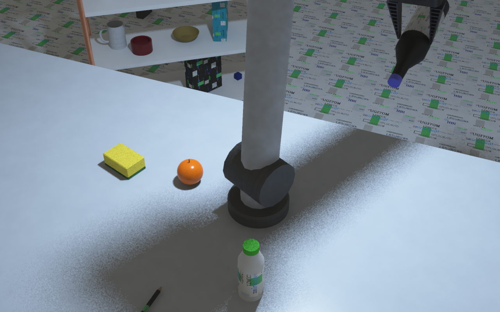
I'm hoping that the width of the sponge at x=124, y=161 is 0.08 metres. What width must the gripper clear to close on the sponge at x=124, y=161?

Roughly 0.06 metres

